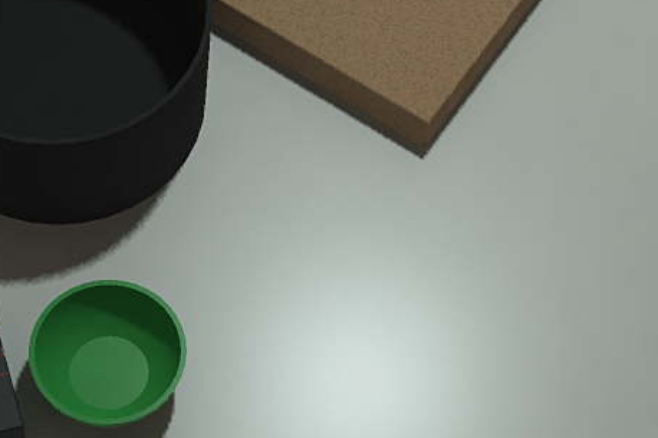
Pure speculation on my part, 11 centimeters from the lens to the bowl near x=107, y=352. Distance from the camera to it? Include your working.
Actual size ≈ 8.2 cm
Opposite edges: (29, 353), (186, 353)
Size in pixels = 186 − 29 = 157 px
Focal length ≈ 2290 px
Distance from the camera = focal length × actual size / size in pixels = 2290 × 8.2 / 157 = 119.6 cm
